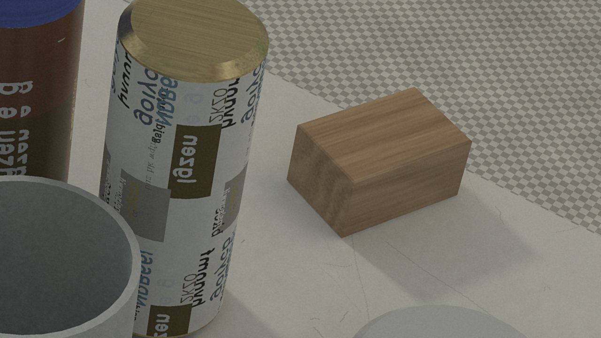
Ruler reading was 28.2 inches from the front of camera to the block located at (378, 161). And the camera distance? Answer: 28.2 inches
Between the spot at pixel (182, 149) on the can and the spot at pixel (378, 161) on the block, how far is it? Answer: around 5.2 inches
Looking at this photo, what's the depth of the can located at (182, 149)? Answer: around 23.8 inches
